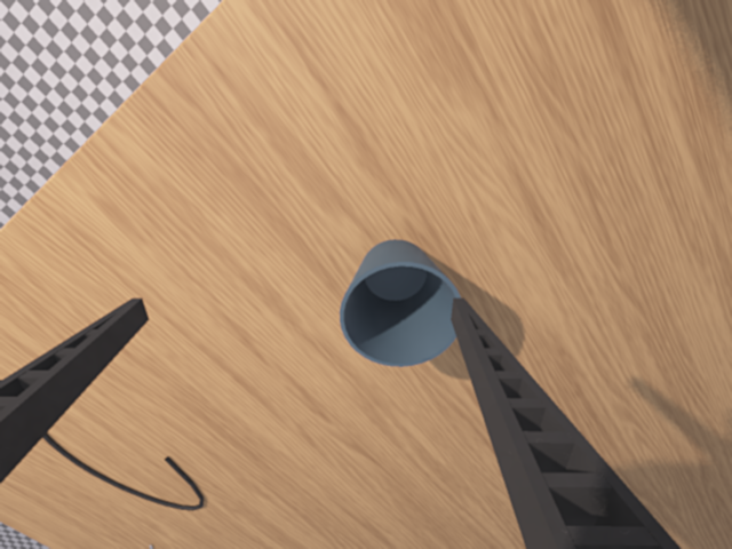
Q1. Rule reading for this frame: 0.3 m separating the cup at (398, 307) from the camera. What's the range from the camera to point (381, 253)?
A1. 0.251 m.

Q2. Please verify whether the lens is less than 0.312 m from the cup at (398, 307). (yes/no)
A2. Yes.

